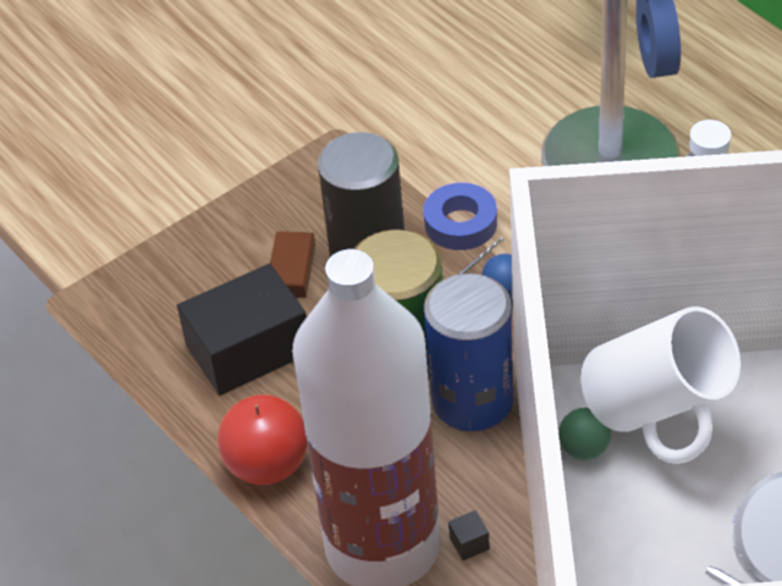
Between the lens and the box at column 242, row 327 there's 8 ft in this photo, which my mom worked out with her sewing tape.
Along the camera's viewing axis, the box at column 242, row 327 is 8 ft out.
